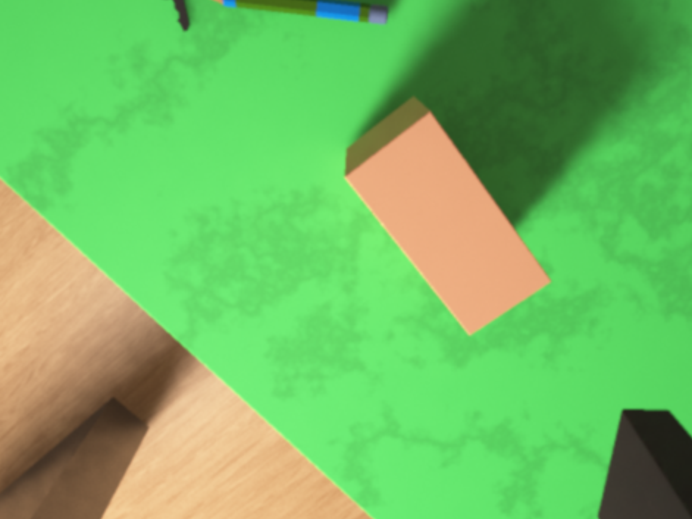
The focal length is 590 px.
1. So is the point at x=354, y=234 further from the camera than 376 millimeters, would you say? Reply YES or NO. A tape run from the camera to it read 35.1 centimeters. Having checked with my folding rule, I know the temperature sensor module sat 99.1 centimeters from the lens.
NO
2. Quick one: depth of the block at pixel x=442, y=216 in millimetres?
Approximately 269 millimeters
